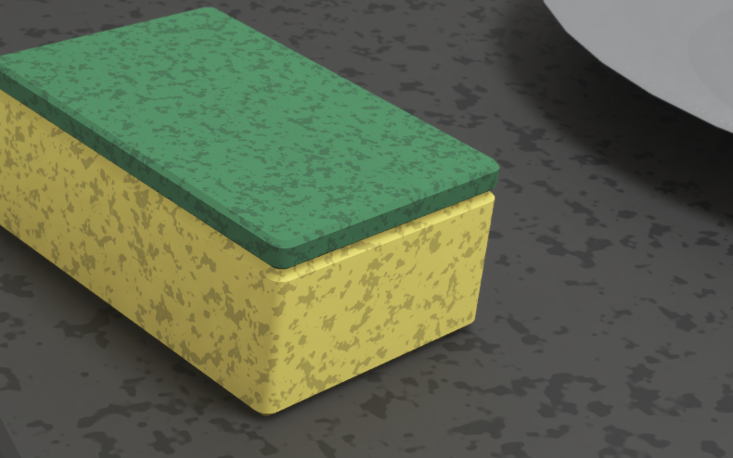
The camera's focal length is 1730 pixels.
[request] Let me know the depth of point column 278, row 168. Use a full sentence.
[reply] The camera sees point column 278, row 168 at a depth of 13.1 inches.
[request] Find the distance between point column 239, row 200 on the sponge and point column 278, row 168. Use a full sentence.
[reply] The vector from point column 239, row 200 on the sponge to point column 278, row 168 has a length of 0.6 inches.
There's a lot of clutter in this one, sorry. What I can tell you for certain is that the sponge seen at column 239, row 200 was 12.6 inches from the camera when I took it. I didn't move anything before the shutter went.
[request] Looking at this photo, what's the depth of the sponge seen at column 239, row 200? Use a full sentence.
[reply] The range from the camera to the sponge seen at column 239, row 200 is 12.6 inches.
